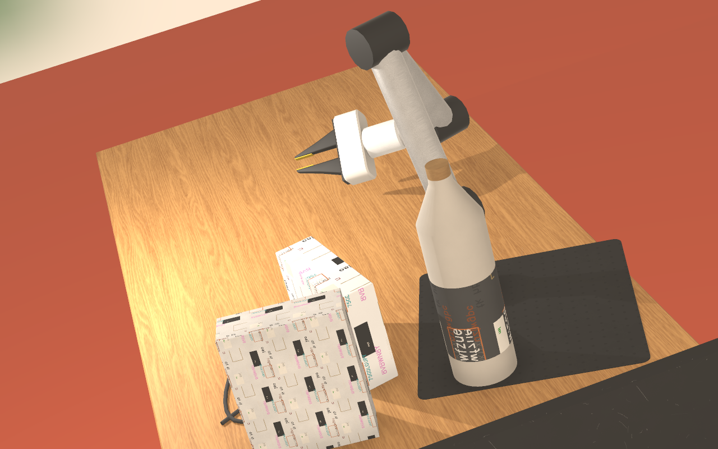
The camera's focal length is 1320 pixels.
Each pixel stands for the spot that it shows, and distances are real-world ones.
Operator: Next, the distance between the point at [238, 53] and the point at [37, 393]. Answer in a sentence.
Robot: The straight-line distance between the point at [238, 53] and the point at [37, 393] is 2.39 metres.
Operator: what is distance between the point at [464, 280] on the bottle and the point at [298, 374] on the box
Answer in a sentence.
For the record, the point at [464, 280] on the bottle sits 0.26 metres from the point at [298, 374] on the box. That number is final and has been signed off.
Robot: The direct distance between the point at [464, 280] on the bottle and the point at [298, 374] on the box works out to 0.26 metres.
